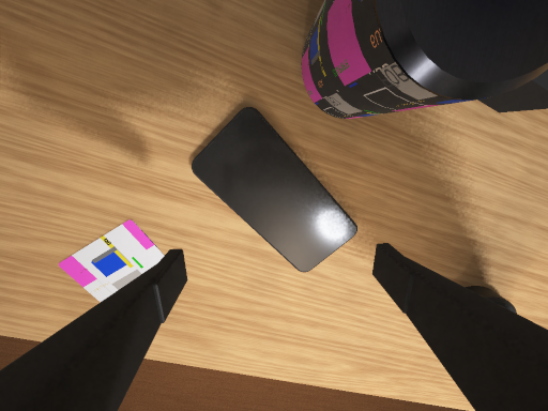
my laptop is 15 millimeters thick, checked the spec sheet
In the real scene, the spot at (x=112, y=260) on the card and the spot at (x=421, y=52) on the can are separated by 252 millimeters, point to point.
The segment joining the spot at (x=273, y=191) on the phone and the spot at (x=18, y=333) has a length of 301 millimeters.
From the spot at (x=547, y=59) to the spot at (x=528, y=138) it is 185 millimeters.
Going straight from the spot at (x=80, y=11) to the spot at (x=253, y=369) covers 359 millimeters.
